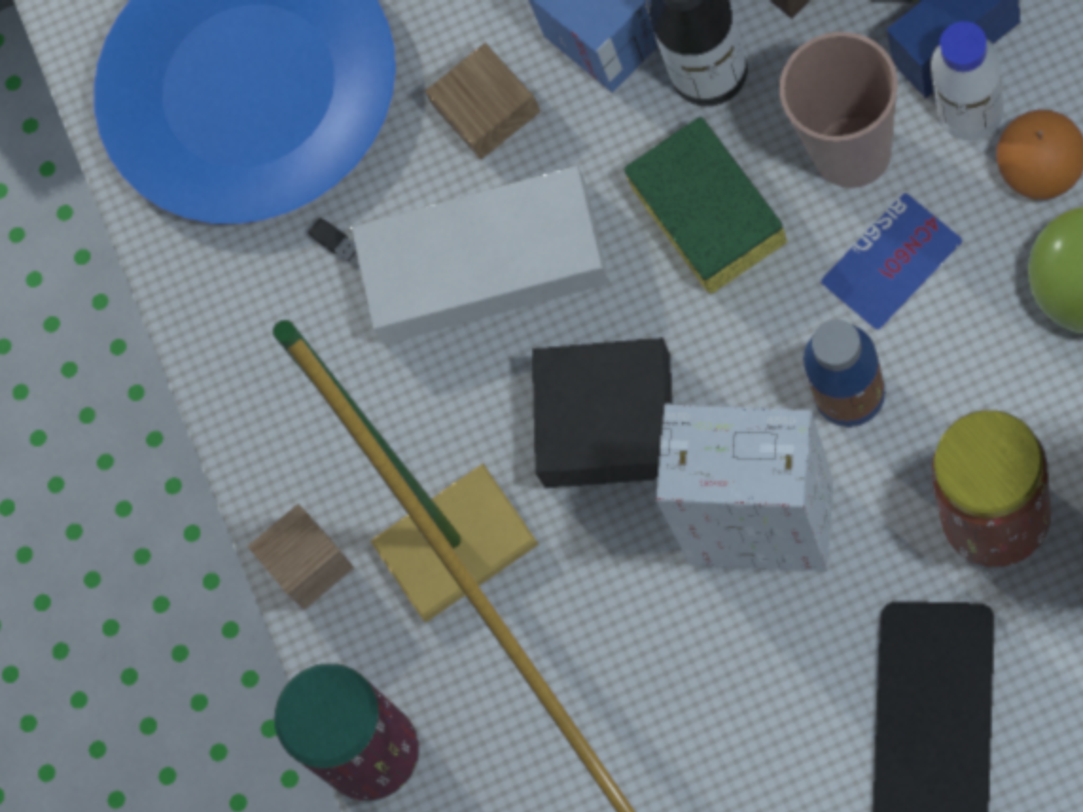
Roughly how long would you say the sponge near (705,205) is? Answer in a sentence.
The overall length of the sponge near (705,205) works out to 0.3 feet.

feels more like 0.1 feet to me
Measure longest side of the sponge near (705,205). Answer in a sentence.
Along its longest axis, the sponge near (705,205) measures 0.3 feet.

